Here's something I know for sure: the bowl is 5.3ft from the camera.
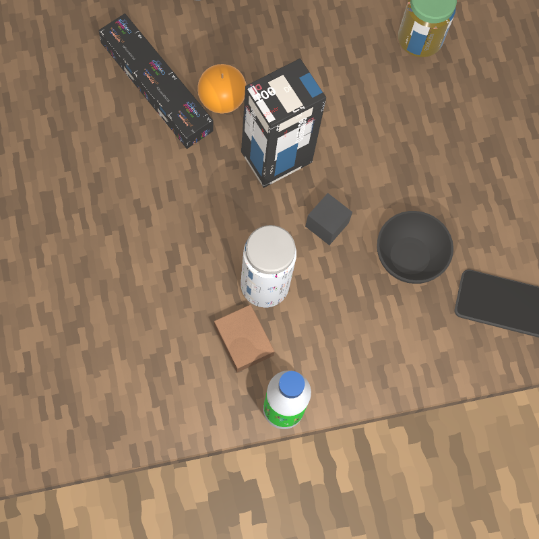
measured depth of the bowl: 5.3ft
